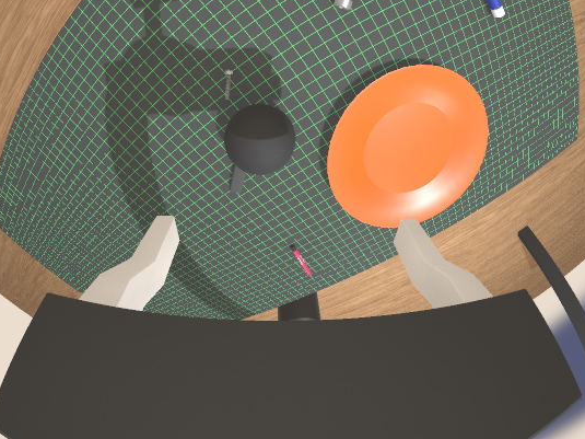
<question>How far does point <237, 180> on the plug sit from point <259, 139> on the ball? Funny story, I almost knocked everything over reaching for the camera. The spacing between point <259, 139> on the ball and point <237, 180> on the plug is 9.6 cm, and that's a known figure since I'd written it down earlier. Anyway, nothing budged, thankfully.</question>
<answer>9.6 cm</answer>
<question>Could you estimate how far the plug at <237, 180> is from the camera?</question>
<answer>about 30 cm</answer>
